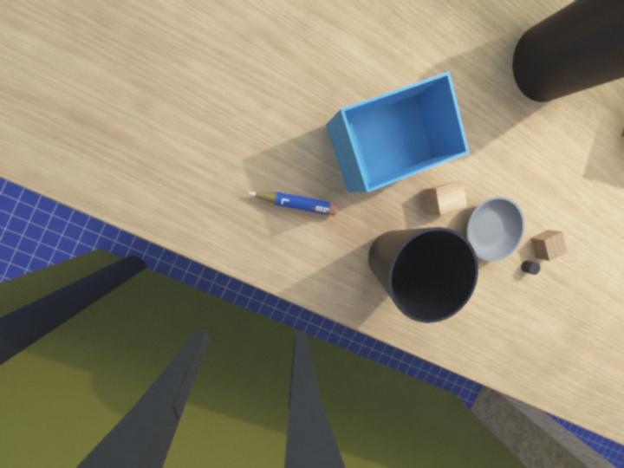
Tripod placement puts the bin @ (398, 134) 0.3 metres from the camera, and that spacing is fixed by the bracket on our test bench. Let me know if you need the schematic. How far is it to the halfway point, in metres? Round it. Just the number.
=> 0.15
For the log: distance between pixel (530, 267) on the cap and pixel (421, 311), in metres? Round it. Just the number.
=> 0.18
